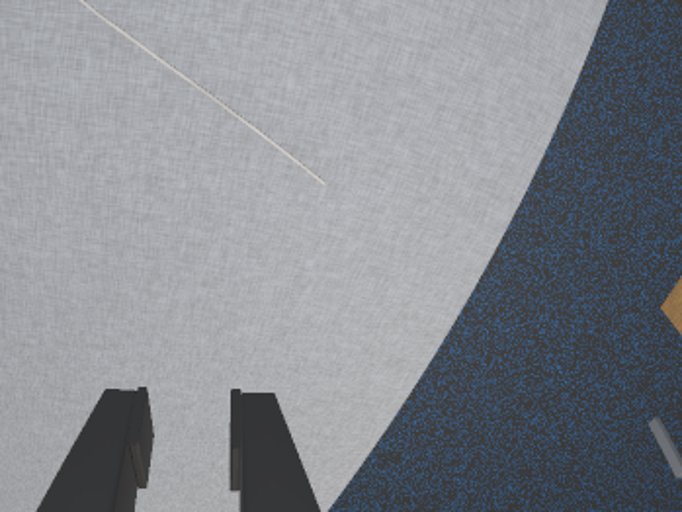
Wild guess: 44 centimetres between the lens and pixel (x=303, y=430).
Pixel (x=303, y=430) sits 53.3 centimetres from the camera.
